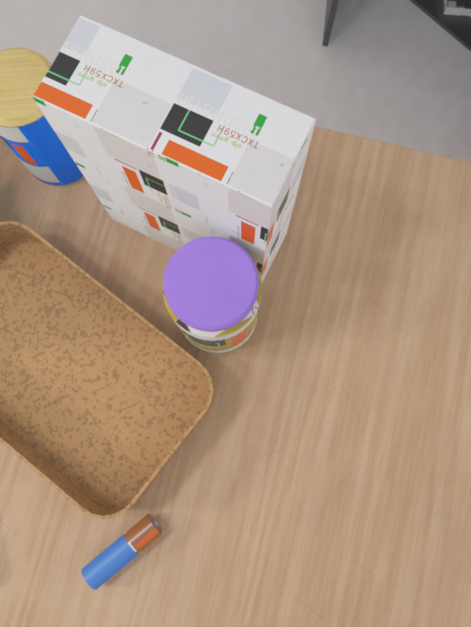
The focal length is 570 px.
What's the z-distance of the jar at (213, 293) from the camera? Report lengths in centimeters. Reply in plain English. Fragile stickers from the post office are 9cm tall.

Around 39cm.

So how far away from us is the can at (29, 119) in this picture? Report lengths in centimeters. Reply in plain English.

Roughly 43cm from the viewpoint.

